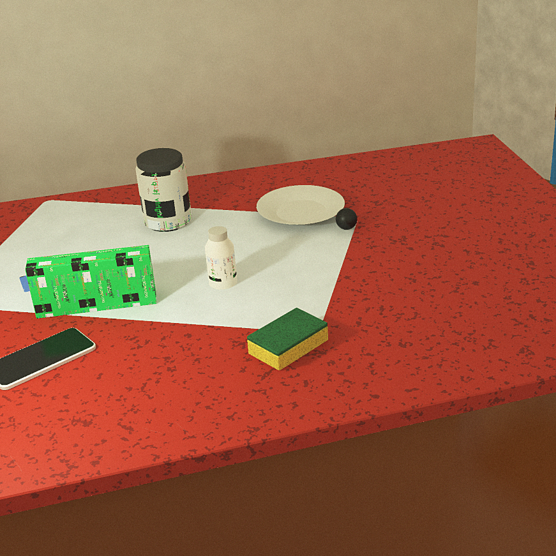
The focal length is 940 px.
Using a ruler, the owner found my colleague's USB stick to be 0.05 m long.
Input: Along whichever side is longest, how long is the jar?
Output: 0.15 m
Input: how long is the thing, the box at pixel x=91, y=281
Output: 0.19 m
